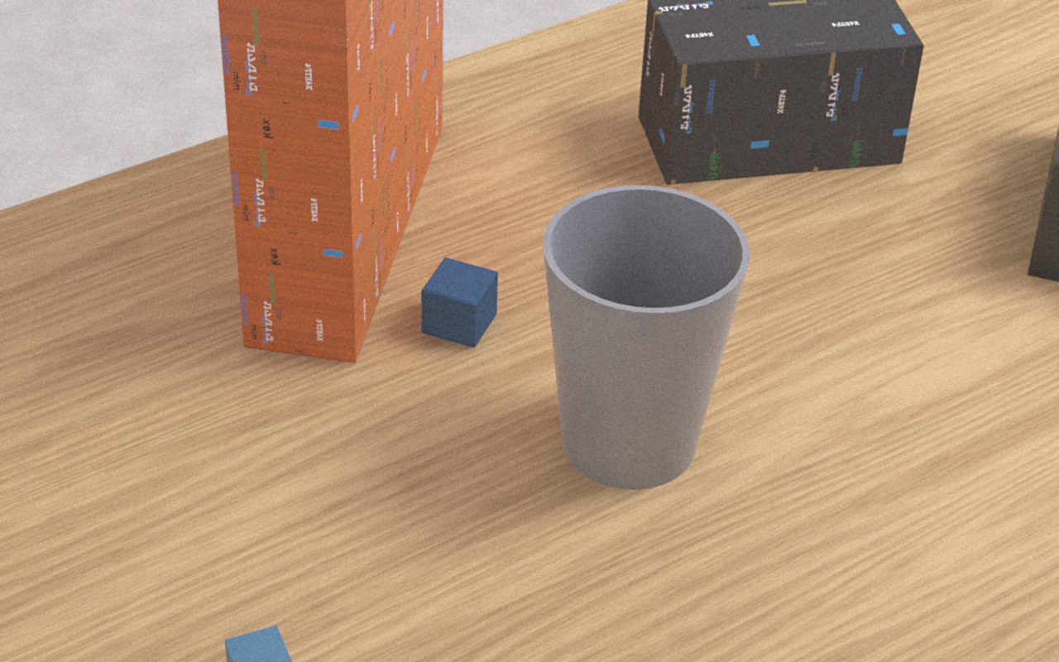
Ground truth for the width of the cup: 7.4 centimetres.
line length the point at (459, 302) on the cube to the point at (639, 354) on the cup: 14.1 centimetres.
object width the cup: 7.4 centimetres.
